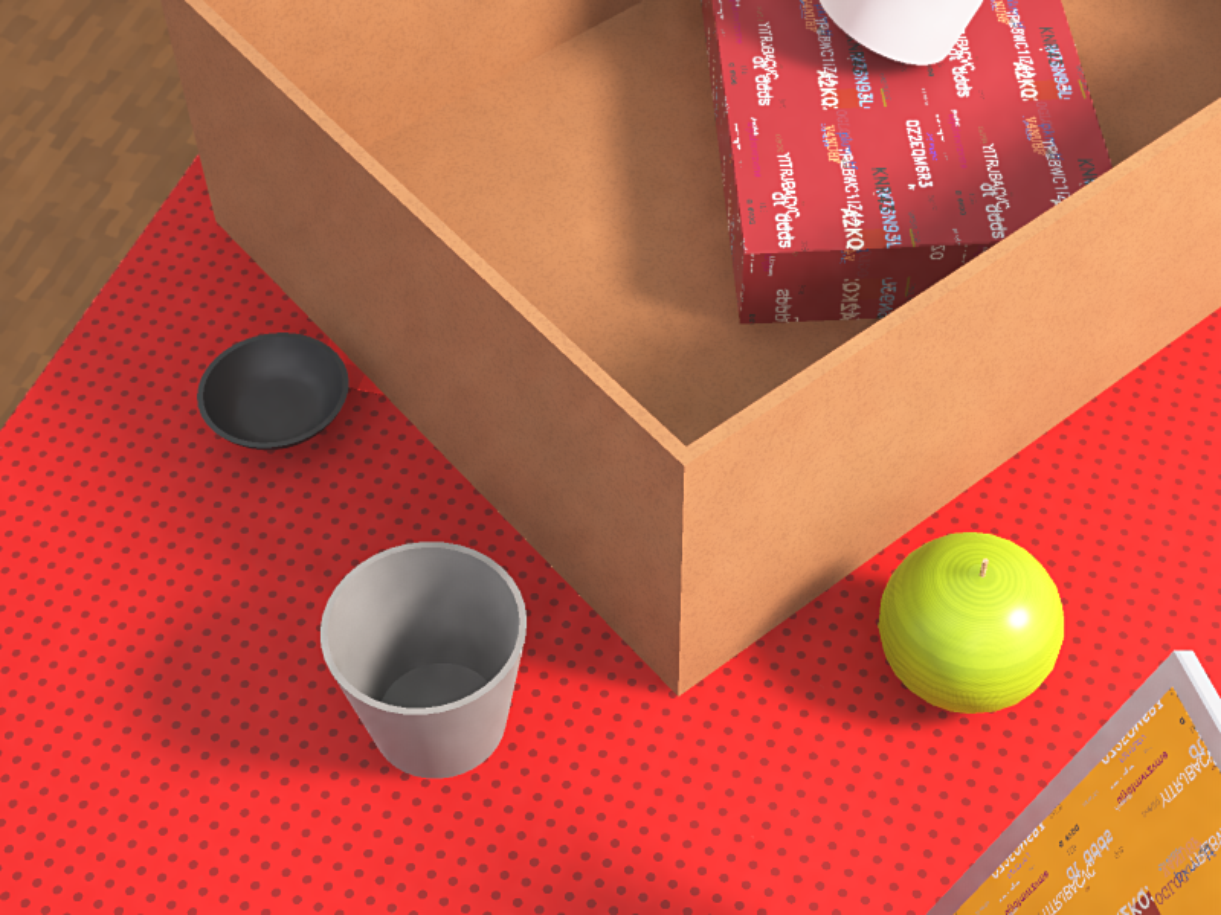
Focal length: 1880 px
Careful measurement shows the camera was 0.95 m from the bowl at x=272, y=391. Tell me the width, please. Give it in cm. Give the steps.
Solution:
Distance from the camera ≈ 95.0 cm, as given
Opposite edges: (197, 391), (347, 391)
Size in pixels = 347 - 197 = 150 px
True size = distance from the camera * size in pixels / focal length = 95.0 * 150 / 1880 = 7.6 cm
